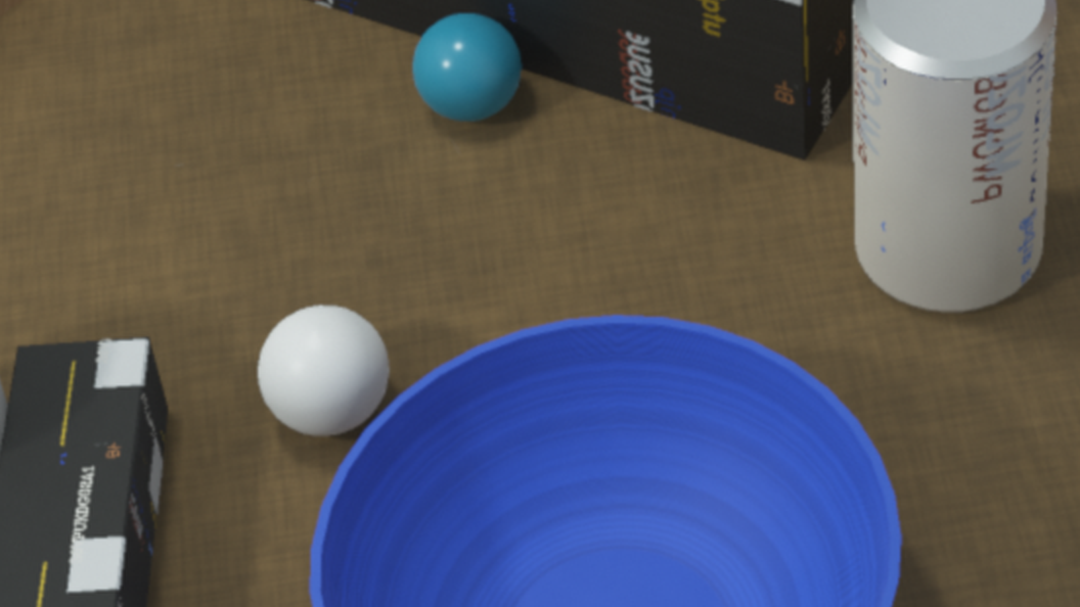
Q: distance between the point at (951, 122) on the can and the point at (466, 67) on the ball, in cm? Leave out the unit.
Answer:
20.4
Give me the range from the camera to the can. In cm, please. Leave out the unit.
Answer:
91.3
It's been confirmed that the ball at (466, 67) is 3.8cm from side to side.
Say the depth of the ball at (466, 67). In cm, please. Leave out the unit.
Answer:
102
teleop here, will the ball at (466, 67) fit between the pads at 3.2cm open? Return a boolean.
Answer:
false
